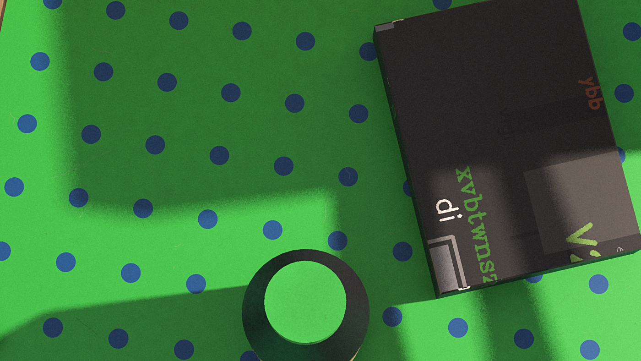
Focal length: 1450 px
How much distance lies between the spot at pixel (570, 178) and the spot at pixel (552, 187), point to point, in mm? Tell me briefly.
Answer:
That's roughly 10 millimetres.
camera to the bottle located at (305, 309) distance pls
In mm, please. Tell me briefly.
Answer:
It's about 531 millimetres away.
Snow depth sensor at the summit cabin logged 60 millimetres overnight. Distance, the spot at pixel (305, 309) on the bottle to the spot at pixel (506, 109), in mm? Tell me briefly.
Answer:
Roughly 194 millimetres.
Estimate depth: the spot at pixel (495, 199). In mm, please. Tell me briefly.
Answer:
Its depth is about 674 millimetres.
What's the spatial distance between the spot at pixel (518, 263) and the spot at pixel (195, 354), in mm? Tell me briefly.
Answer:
My estimate is 157 millimetres.
